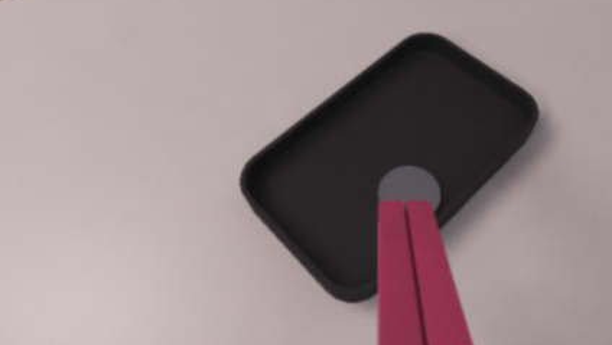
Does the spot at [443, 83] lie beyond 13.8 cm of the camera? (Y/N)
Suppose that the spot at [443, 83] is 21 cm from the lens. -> Y
